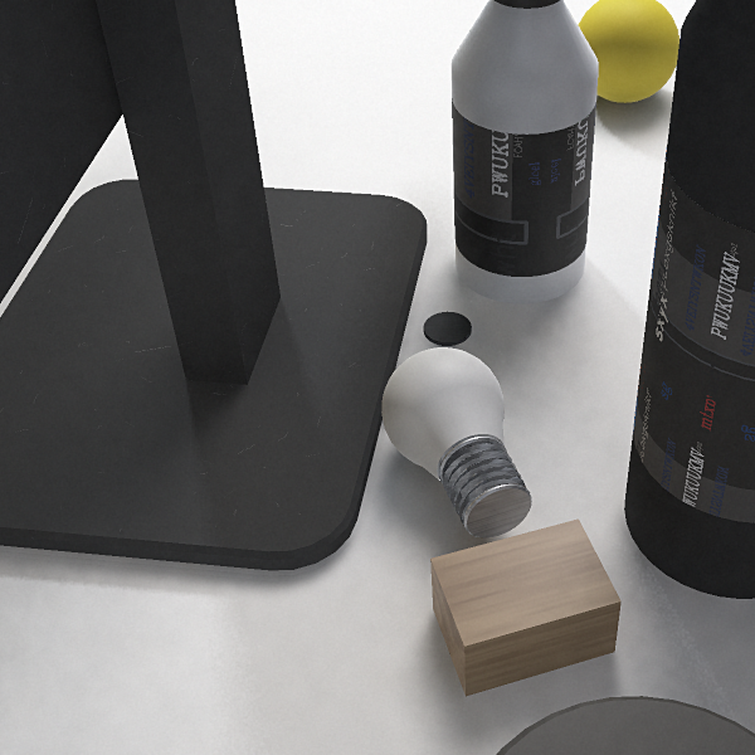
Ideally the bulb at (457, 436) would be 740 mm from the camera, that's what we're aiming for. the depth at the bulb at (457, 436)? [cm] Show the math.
Actual size ~ 7.0 cm
Endpoints: (403, 363), (529, 508)
Apparent size = sqrt((529 - 403)**2 + (508 - 363)**2) = 192 px
Focal length ~ 1190 px
Depth = focal length * actual size / apparent size = 1190 * 7.0 / 192 = 43.4 cm
